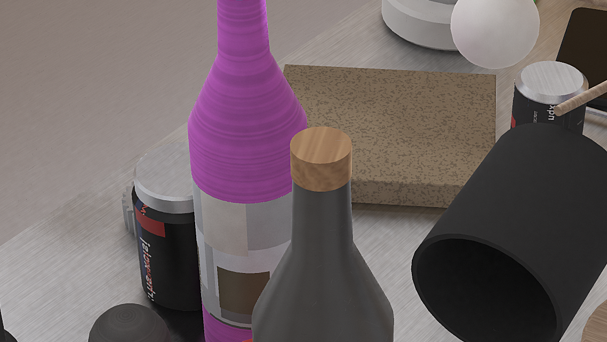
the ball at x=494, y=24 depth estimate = 34.3 inches.
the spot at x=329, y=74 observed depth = 48 inches.
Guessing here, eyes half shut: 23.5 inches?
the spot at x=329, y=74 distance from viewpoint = 48 inches.
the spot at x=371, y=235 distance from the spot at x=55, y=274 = 9.6 inches.
